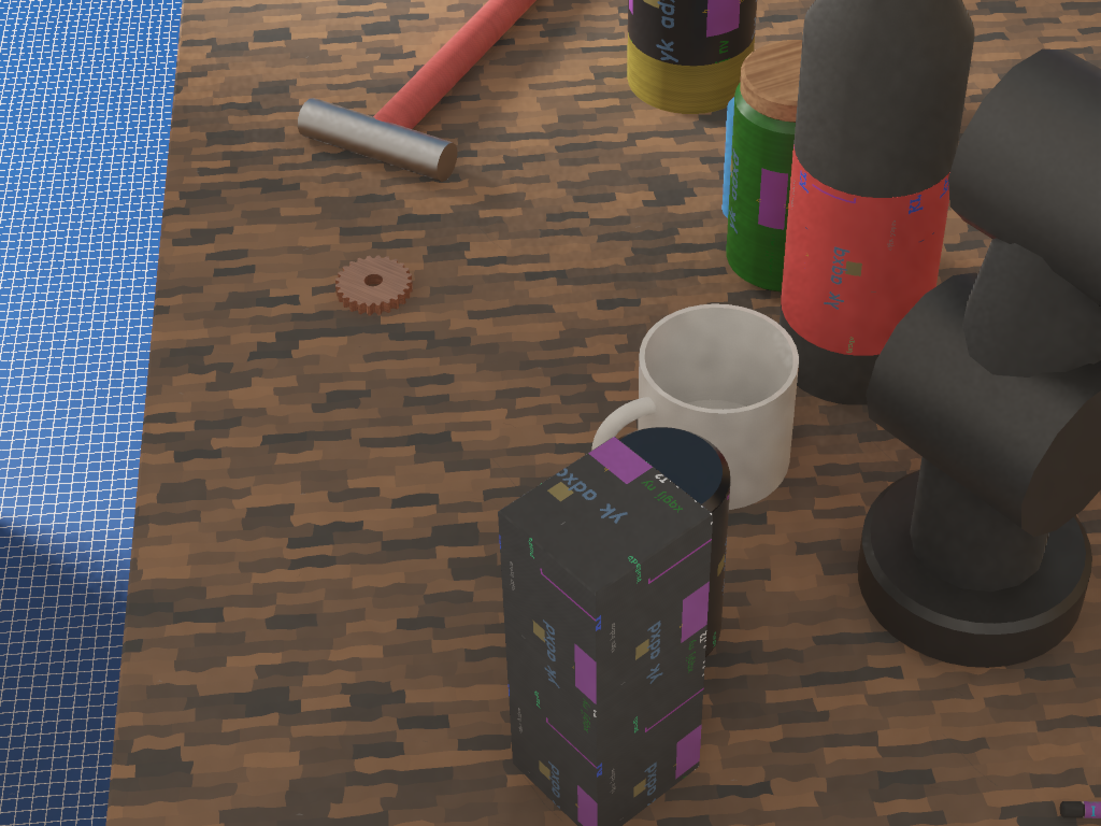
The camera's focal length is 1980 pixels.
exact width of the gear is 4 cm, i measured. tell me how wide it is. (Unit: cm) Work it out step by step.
Actual size ≈ 4.0 cm (your figure)
No estimate is needed, so the answer is 4.0 cm.
